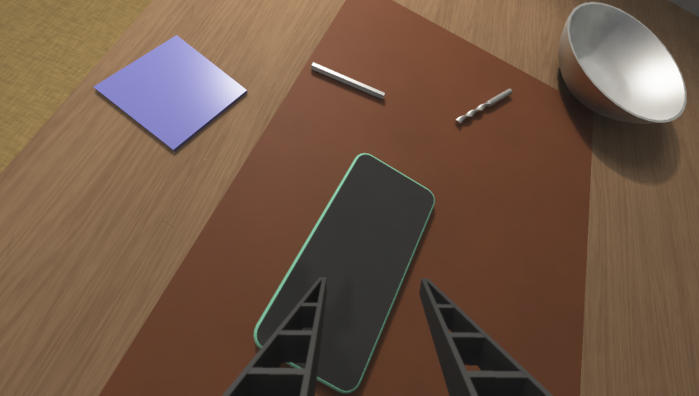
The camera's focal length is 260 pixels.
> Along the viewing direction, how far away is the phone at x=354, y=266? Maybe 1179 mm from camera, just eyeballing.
Approximately 187 mm
